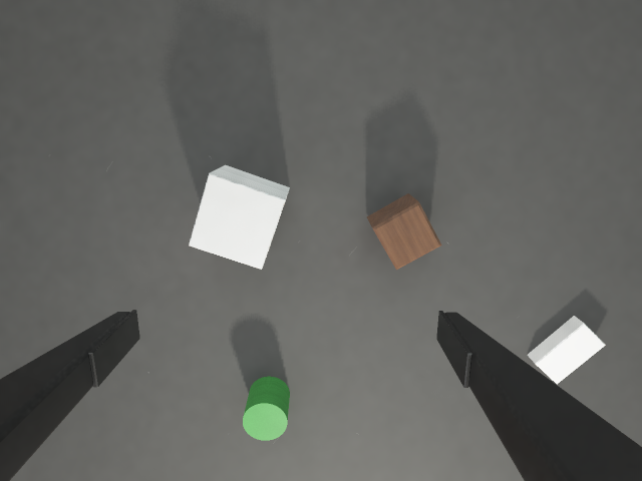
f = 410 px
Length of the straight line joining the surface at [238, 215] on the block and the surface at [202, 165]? 5.5 cm
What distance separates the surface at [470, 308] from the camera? 28 cm
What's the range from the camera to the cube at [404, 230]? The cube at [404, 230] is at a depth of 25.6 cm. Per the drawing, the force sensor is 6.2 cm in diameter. 25.6 cm
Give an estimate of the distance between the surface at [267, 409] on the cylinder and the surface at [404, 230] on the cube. 15.9 cm
